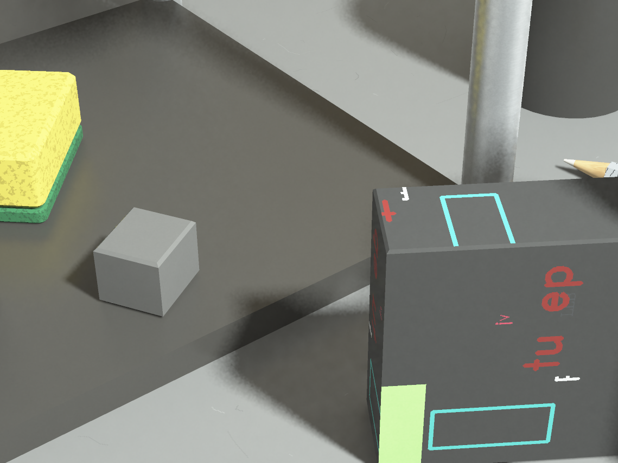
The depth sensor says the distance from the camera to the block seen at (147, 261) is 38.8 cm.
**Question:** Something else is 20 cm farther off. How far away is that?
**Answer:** 58.8 cm

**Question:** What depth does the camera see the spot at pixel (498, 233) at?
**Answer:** ~32.1 cm

